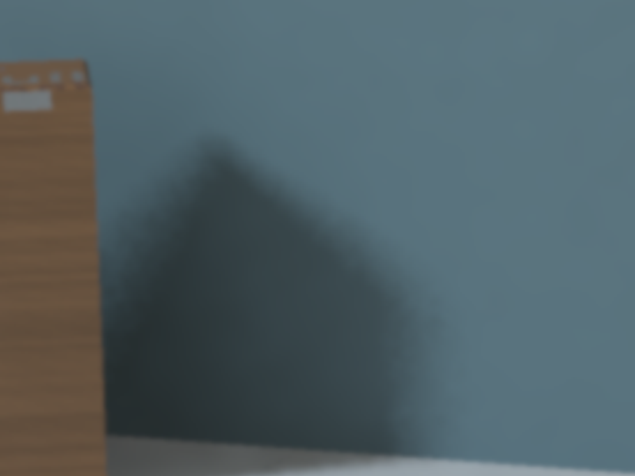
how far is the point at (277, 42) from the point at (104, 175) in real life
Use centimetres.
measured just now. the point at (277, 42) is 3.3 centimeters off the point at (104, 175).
3.3 centimeters
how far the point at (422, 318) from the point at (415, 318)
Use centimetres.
0.1 centimeters
